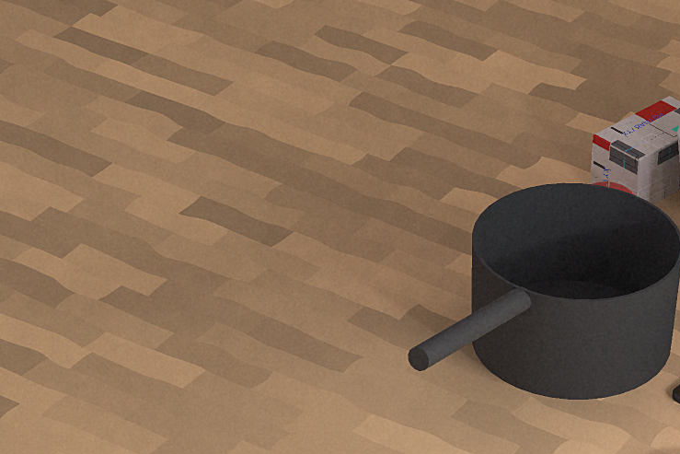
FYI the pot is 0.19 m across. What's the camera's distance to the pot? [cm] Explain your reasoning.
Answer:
Real size = 19.0 cm (given)
Opposite edges: (472, 270), (674, 311)
Apparent size = sqrt((674 - 472)^2 + (311 - 270)^2) = 206 px
Focal length: about 2490 px
Depth = focal length * real size / apparent size = 2490 * 19.0 / 206 = 229.7 cm
